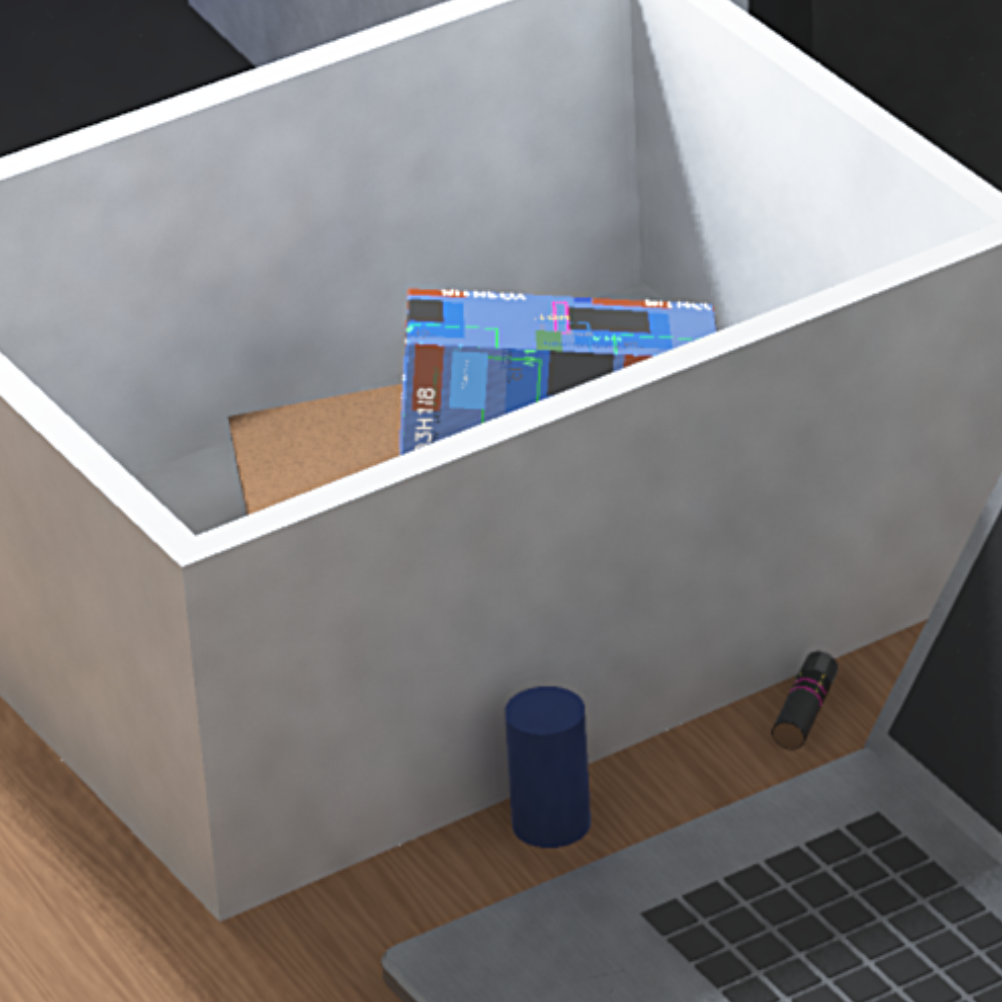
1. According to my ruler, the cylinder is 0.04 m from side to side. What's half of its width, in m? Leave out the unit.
0.02
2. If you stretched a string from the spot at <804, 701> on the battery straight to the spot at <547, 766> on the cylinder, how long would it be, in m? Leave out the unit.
0.16
